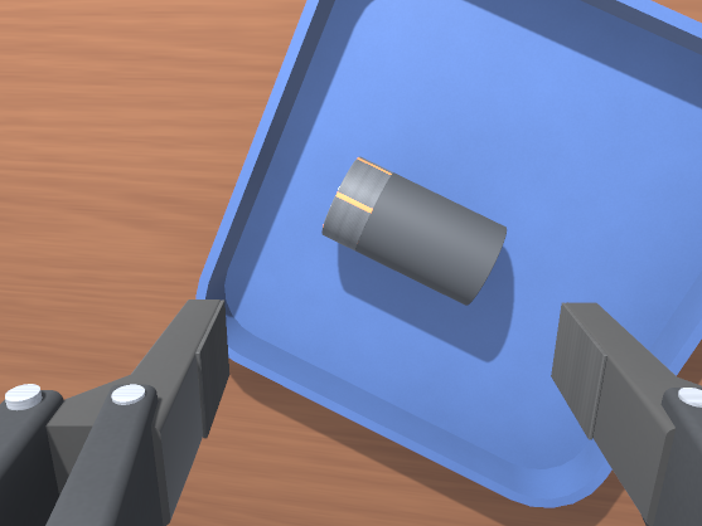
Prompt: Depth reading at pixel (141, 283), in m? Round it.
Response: Roughly 0.28 m

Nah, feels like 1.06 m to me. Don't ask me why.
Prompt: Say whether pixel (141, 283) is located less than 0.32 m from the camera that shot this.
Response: Yes

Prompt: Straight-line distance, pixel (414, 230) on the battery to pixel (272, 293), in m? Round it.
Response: Roughly 0.08 m

